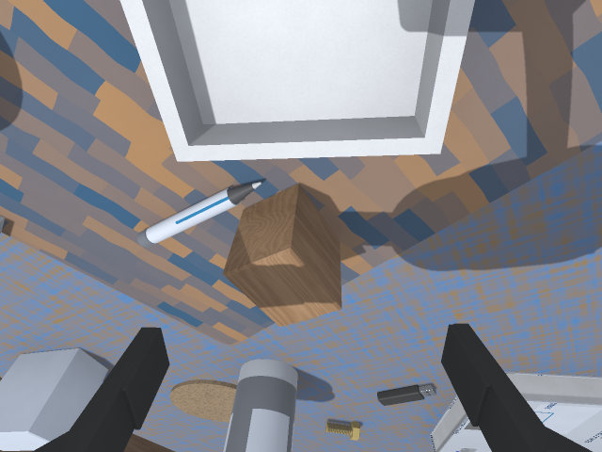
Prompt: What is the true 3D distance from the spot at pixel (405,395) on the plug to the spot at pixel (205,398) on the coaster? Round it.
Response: roughly 20 centimetres

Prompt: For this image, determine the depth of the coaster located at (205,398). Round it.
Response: roughly 35 centimetres

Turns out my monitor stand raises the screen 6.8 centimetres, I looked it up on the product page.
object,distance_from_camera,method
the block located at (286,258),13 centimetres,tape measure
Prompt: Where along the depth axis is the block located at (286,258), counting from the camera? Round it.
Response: 13 centimetres

